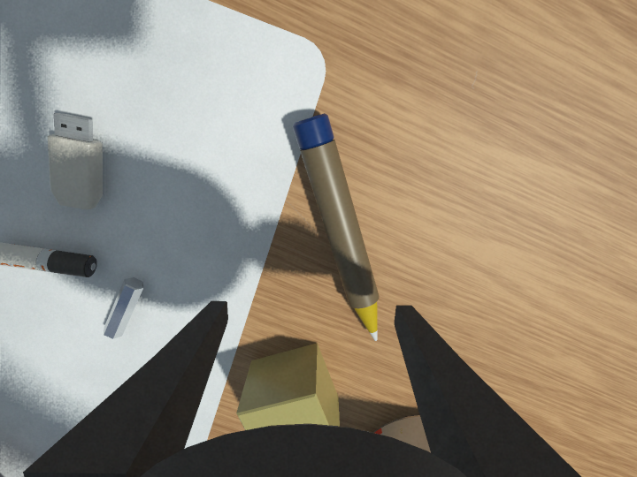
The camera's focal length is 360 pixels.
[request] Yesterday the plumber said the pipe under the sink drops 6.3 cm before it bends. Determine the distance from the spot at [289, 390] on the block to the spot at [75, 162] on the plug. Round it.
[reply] 13 cm
